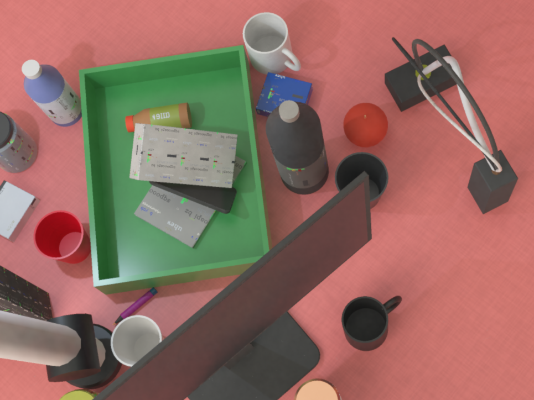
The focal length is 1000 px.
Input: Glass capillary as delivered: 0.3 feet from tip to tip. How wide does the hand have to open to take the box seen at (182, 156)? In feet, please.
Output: 0.3
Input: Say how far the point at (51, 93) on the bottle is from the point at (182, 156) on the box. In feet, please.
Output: 0.8
